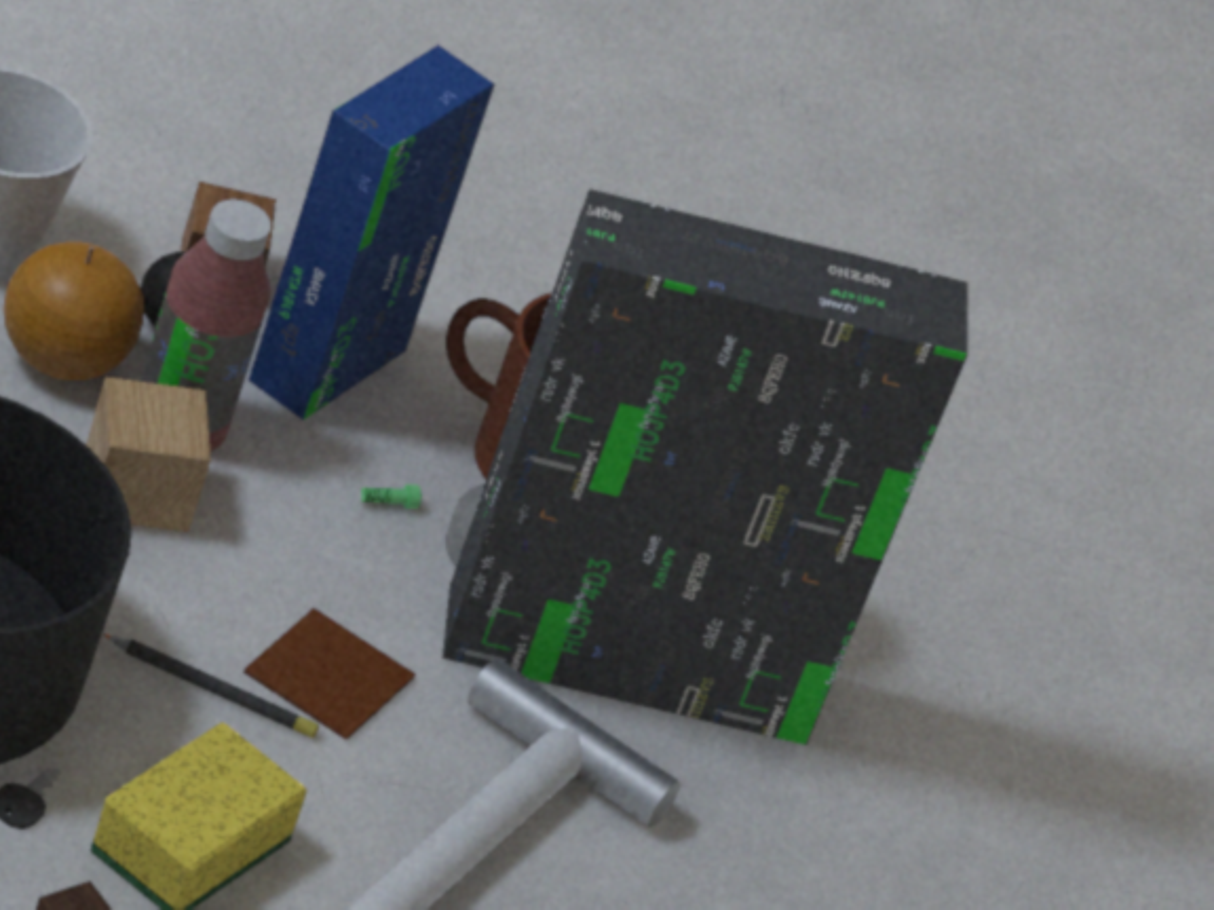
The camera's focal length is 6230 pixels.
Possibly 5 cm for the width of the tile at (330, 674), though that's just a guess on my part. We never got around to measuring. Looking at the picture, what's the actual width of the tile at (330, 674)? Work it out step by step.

Depth ≈ 304.7 cm
Endpoints: (278, 640), (381, 707)
Size in pixels = √((381 - 278)² + (707 - 640)²) = 123 px
Real size = depth × size in pixels / focal length = 304.7 × 123 / 6230 = 6.0 cm
